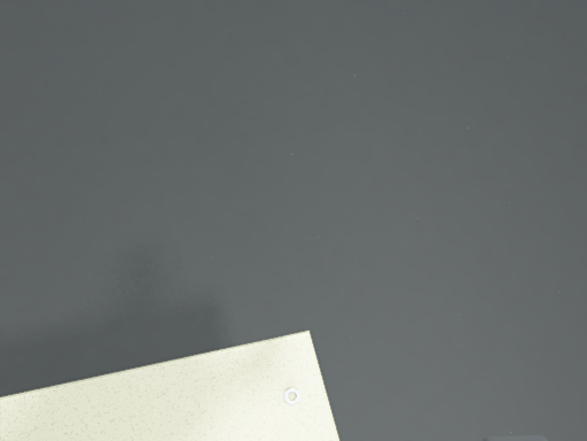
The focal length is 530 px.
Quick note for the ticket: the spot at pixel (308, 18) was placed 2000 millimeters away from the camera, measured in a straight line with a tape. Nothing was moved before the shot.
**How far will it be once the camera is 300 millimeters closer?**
Going by the figure you gave, it's 1700 millimeters.

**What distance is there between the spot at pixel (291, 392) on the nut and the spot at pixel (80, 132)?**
I get 1476 millimeters.

